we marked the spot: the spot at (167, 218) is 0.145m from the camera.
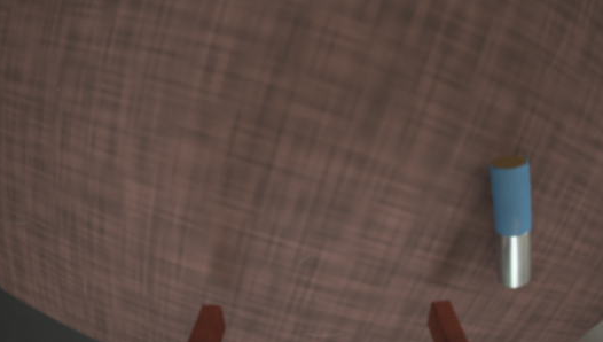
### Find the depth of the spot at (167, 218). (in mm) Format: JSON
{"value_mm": 145}

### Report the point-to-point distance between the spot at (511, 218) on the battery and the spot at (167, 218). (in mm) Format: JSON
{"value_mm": 139}

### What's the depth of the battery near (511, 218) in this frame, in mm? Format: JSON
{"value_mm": 118}

